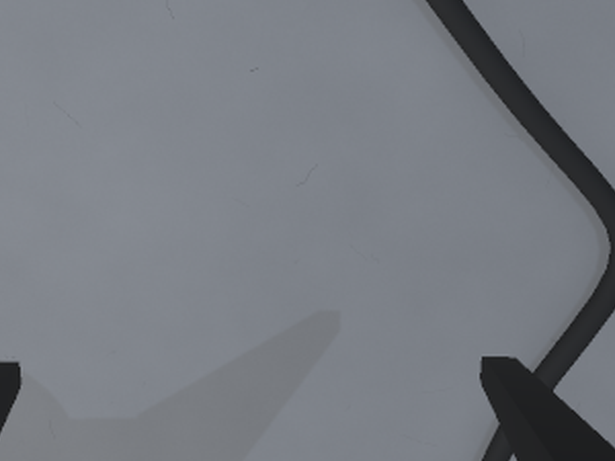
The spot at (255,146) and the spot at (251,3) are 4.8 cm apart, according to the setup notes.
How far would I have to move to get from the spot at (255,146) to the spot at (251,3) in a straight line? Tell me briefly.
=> It's 4.8 cm, as stated.
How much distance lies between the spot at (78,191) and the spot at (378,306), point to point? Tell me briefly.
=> I get 11.5 cm.
